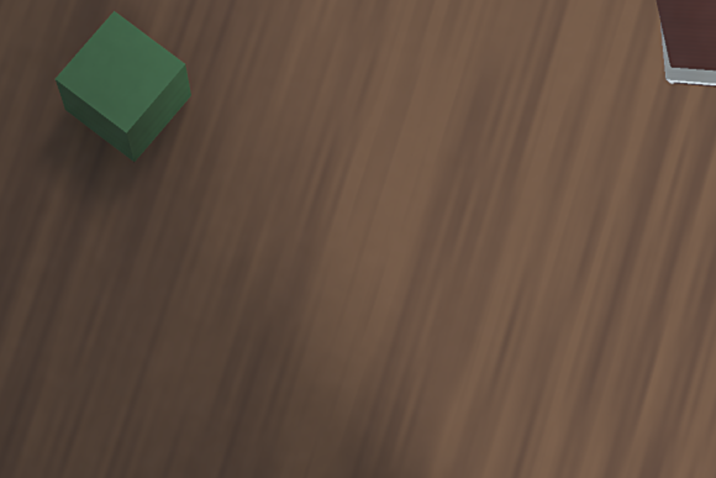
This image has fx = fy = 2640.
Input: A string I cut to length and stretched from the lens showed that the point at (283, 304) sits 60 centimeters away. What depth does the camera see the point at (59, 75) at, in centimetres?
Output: 59
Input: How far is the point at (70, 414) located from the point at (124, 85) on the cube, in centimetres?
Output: 7
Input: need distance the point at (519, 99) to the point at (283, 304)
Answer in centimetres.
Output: 7
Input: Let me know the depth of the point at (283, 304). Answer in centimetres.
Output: 60
